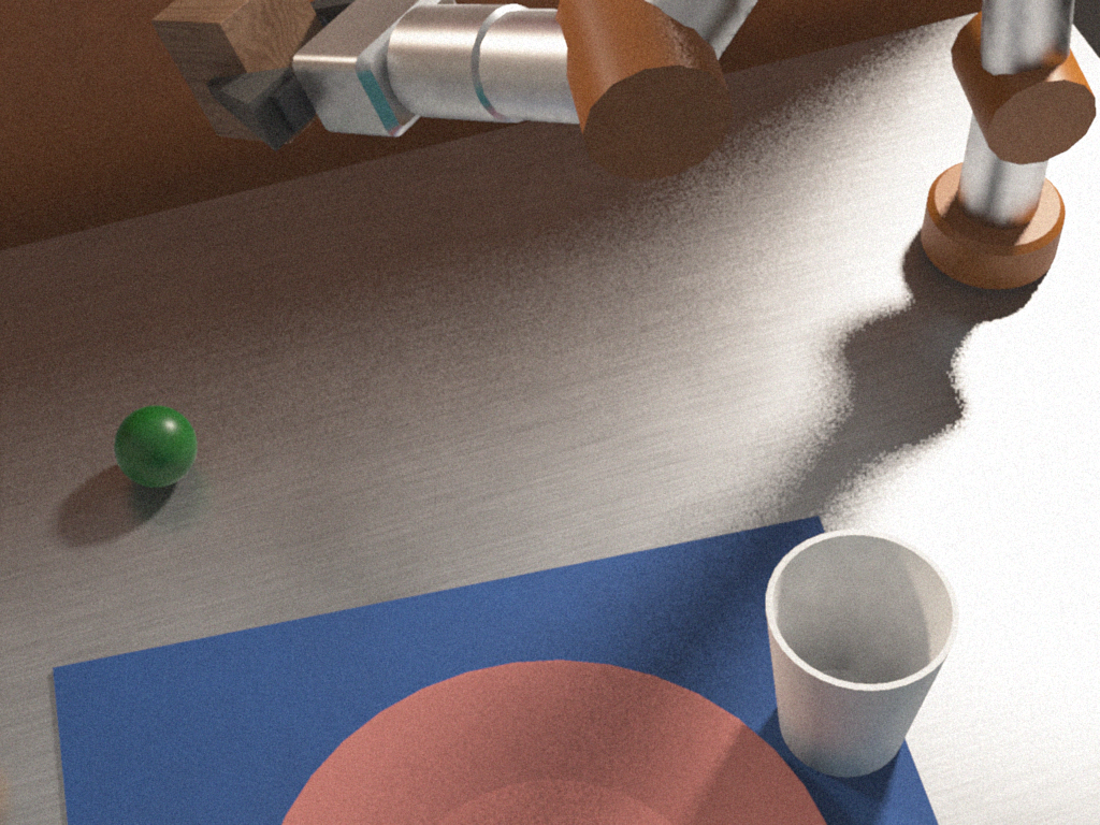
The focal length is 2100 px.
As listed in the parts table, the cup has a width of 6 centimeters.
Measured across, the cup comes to 6 centimeters.
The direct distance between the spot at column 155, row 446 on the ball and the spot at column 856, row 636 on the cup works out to 28 centimeters.
